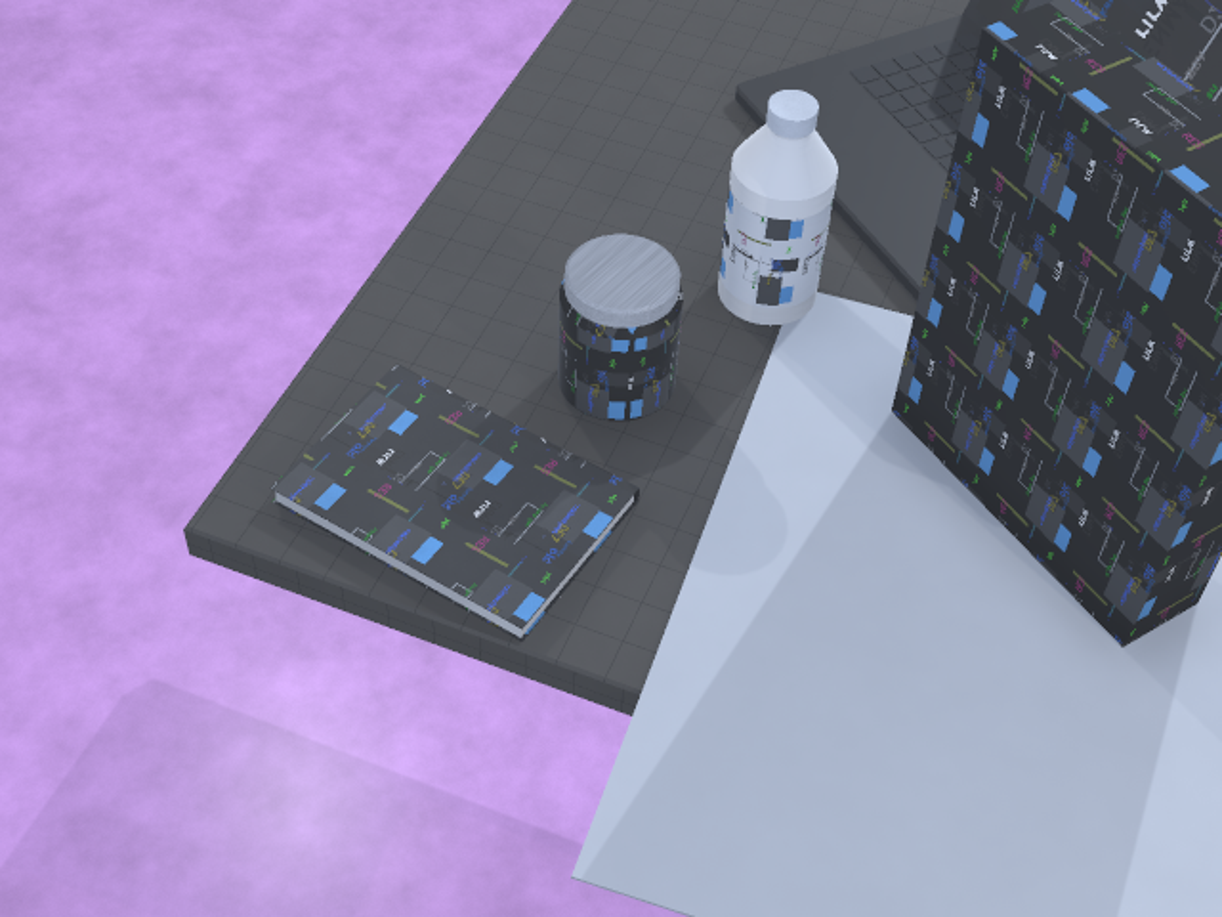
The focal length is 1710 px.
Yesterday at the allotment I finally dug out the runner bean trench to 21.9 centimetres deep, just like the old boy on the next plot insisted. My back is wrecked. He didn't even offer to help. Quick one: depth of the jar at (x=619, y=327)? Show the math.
True size ~ 7.0 cm
Edges: (560, 326), (679, 330)
Apparent size = sqrt((679 - 560)**2 + (330 - 326)**2) = 119 px
Distance from the camera = focal length * true size / apparent size = 1710 * 7.0 / 119 = 100.6 cm
